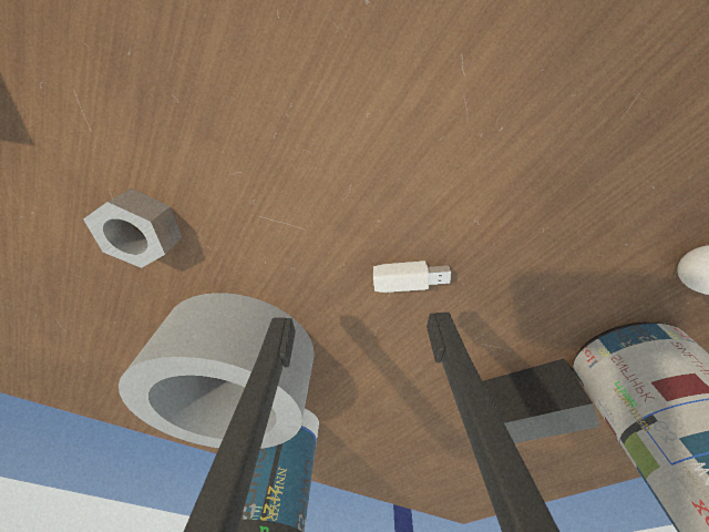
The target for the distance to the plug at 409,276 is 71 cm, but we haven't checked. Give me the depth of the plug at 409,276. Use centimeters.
Roughly 15.4 centimeters.
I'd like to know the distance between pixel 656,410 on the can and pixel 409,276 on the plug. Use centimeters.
Roughly 14.5 centimeters.
